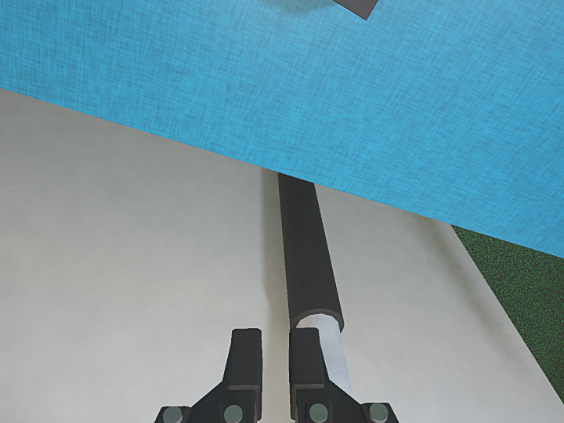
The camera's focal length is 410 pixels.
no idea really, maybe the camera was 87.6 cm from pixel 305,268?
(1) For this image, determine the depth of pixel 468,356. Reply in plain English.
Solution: The camera is separated from pixel 468,356 by 80.3 cm.
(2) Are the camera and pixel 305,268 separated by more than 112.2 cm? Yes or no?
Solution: no
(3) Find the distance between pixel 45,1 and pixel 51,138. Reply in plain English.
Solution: The direct distance between pixel 45,1 and pixel 51,138 works out to 55 cm.
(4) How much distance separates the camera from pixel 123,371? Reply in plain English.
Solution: The camera is separated from pixel 123,371 by 53.3 cm.
